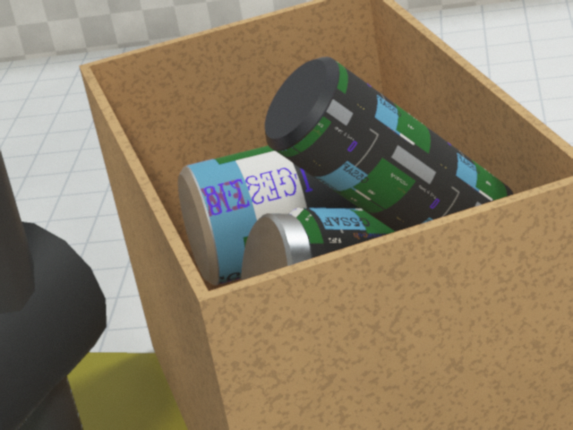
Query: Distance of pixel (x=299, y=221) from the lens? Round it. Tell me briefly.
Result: 72 centimeters, roughly.
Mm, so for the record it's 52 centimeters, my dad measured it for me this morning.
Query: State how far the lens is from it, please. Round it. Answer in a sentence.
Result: That's 52 centimeters.
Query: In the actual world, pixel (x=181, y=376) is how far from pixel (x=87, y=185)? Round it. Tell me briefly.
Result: 31 centimeters
